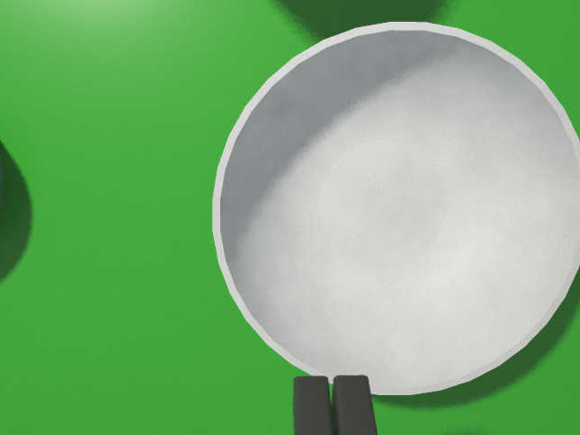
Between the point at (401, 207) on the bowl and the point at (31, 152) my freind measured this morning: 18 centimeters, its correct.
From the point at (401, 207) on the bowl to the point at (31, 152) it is 18 centimeters.
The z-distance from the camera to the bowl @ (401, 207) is 26 centimeters.
